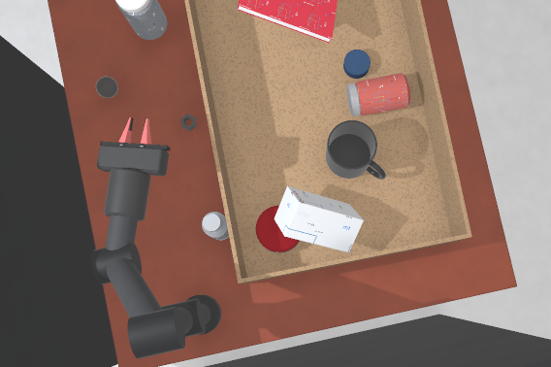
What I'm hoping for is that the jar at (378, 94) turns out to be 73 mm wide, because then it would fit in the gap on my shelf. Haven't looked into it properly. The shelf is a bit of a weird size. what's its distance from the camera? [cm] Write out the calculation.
True size ≈ 6.2 cm
Edges: (375, 77), (382, 112)
Size in the image = √((382 − 375)² + (112 − 77)²) = 36 px
Focal length ≈ 660 px
Depth = focal length × true size ÷ size in the image = 660 × 6.2 ÷ 36 = 113.7 cm
